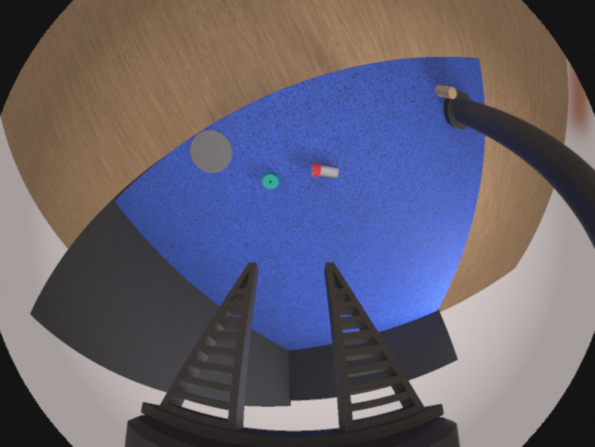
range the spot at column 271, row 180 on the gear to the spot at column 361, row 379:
115 cm
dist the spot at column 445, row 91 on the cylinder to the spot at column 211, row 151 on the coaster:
47 cm
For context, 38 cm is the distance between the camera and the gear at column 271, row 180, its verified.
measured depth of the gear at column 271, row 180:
38 cm
